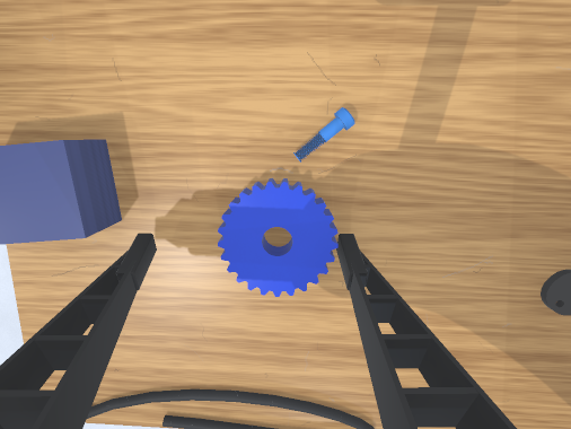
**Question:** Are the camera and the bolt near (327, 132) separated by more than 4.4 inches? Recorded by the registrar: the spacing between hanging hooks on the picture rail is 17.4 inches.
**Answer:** Yes

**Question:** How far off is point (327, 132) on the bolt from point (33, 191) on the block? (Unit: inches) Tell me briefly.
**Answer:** Looks like 4.9 inches.

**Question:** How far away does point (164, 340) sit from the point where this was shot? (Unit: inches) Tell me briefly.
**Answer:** 6.9 inches from the camera.

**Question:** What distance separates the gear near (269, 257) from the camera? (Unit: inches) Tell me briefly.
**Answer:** Roughly 5.8 inches from the viewpoint.

